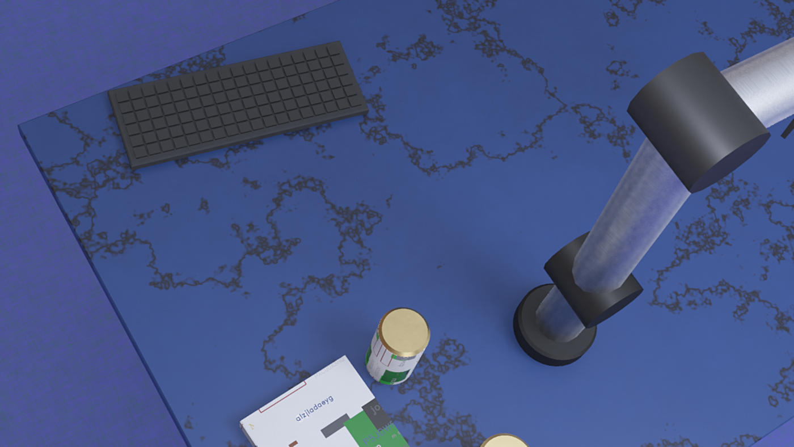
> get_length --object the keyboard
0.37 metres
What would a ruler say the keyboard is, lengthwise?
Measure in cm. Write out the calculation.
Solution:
Real size ≈ 37.0 cm (your figure)
So the length is 37.0 cm.
